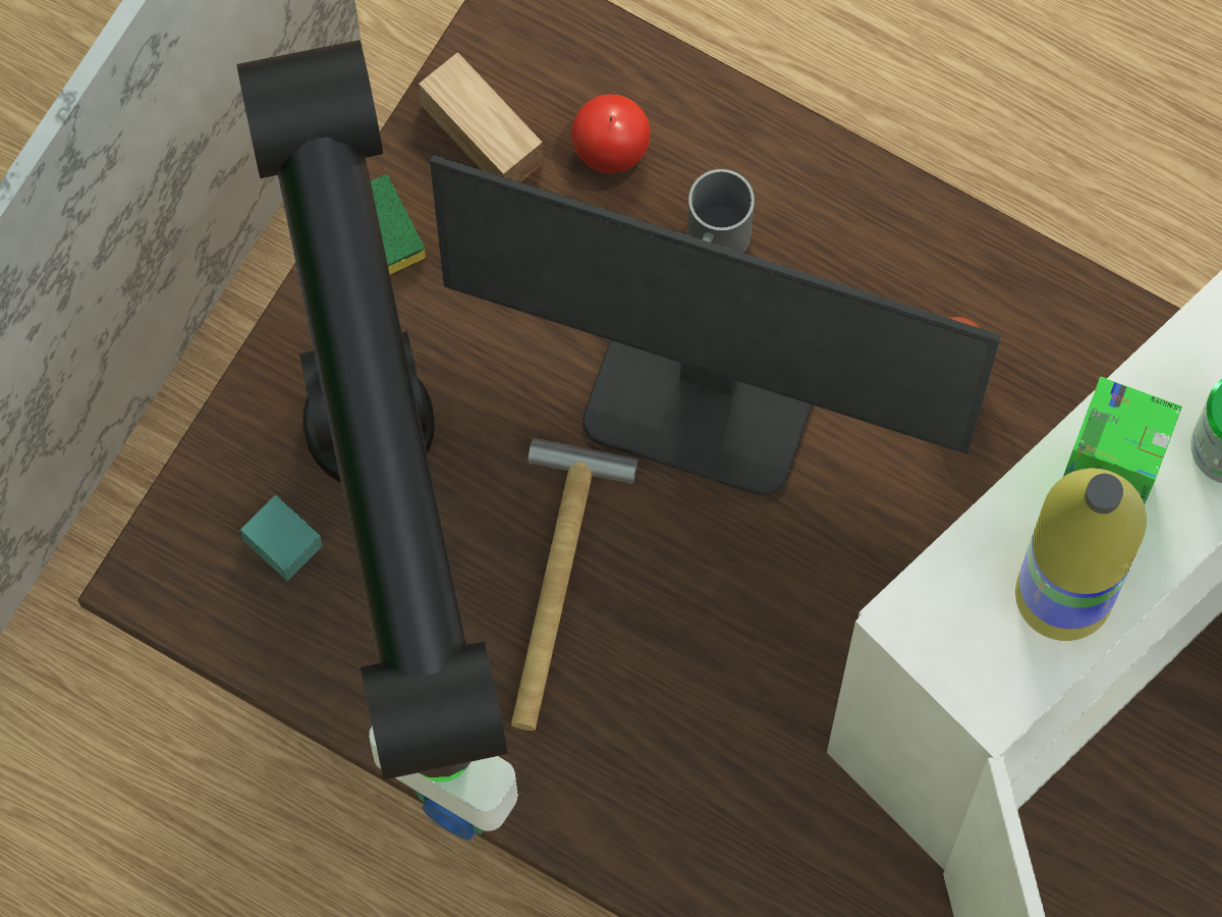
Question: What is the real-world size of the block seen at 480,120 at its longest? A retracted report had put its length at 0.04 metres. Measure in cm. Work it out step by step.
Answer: Depth ≈ 426.8 cm
Edge pixels: (433, 72), (529, 174)
Size in pixels = √((529 − 433)² + (174 − 72)²) = 140 px
Focal length ≈ 4090 px
True size = depth × size in pixels ÷ focal length = 426.8 × 140 ÷ 4090 = 14.6 cm
